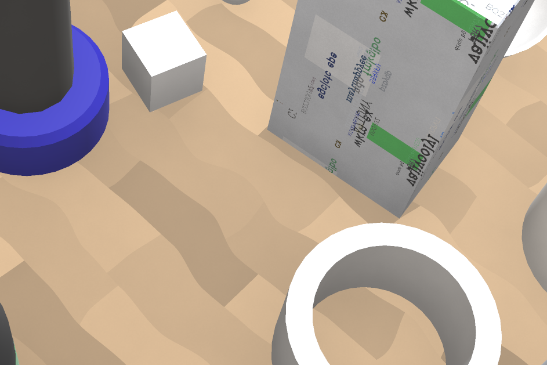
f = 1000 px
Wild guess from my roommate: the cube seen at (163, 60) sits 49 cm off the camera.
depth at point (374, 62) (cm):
45.7
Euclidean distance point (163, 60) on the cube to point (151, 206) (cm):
7.7
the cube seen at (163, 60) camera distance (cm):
52.6
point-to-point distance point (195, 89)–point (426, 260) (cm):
16.7
